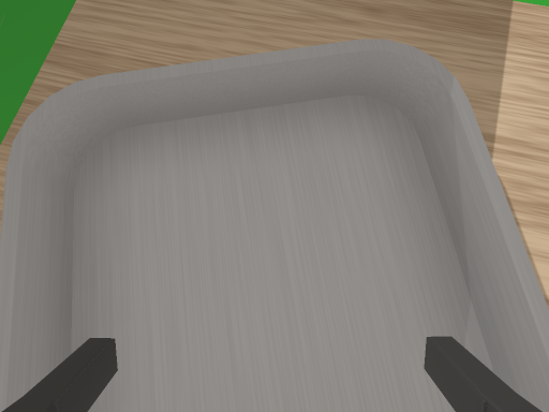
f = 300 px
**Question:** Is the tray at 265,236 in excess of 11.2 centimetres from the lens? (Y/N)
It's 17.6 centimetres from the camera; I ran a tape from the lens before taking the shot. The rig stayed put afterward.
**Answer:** Y

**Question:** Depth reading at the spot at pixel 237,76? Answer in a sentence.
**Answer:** The range from the camera to the spot at pixel 237,76 is 16.7 centimetres.

